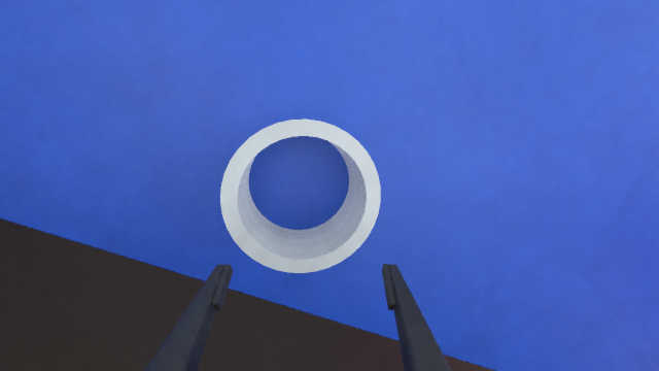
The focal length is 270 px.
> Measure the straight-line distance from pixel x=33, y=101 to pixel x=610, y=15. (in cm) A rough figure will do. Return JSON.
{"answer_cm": 41}
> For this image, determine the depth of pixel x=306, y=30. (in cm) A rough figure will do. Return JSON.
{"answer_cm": 18}
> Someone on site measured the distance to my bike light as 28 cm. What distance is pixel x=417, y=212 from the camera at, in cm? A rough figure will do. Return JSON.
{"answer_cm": 23}
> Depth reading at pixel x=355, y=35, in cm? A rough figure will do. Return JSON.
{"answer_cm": 19}
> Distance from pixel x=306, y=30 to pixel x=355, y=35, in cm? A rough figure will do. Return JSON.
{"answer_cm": 3}
